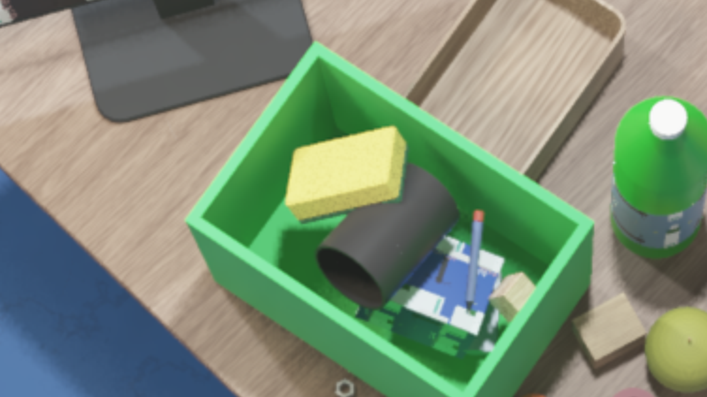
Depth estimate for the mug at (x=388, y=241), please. 2.47 m
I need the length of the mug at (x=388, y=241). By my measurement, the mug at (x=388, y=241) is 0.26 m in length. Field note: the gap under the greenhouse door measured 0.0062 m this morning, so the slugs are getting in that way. 0.26 m
